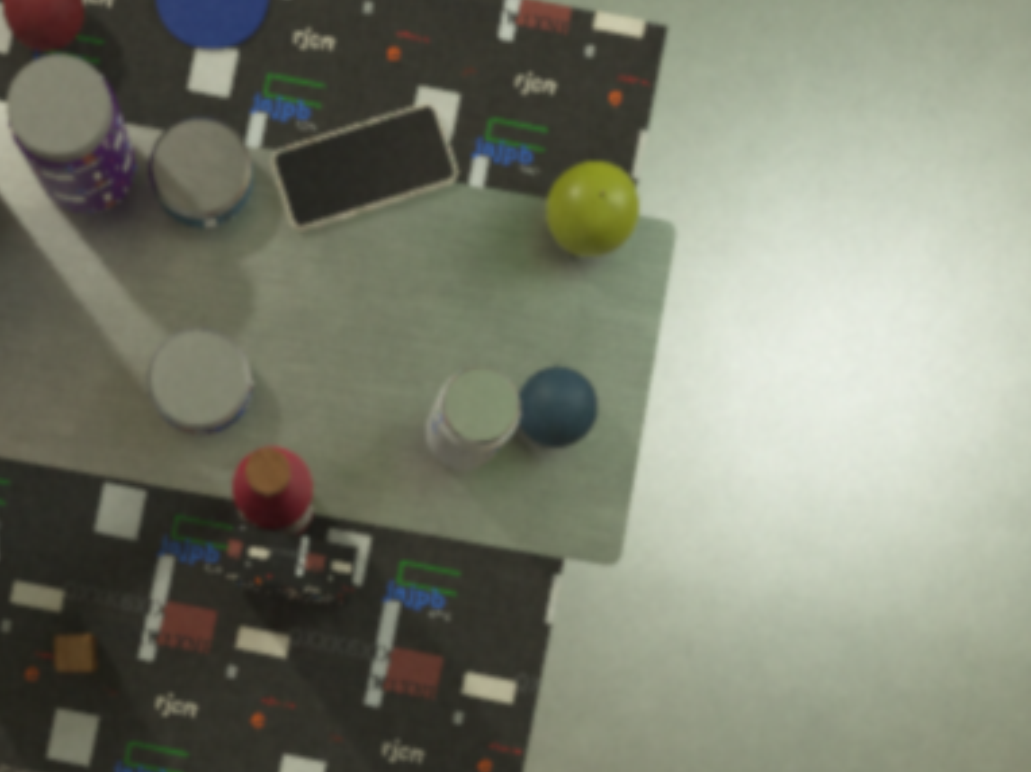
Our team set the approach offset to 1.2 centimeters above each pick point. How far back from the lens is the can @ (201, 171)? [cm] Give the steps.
Actual size ≈ 8.4 cm
Edge pixels: (149, 171), (252, 171)
Size in pixels = 252 − 149 = 103 px
Focal length ≈ 1430 px
Depth = focal length × actual size / size in pixels = 1430 × 8.4 / 103 = 116.6 cm
